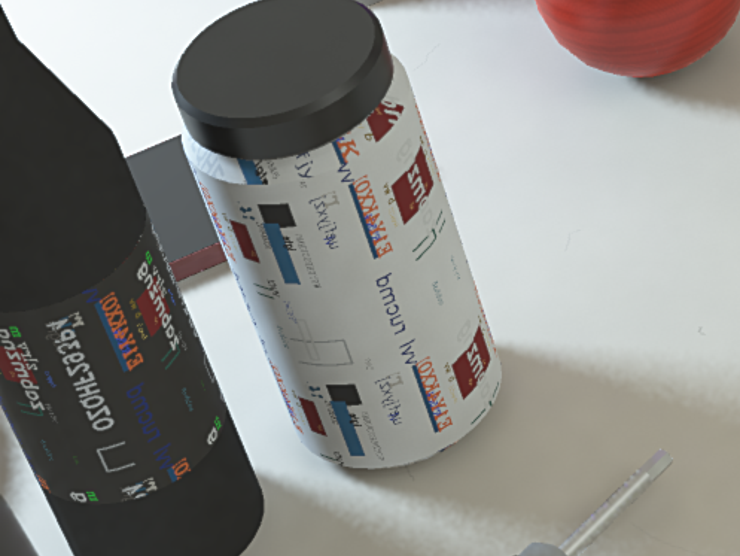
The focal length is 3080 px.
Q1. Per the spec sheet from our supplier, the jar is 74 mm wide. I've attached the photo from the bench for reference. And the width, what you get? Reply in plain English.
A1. The true width of the jar is 74 mm.

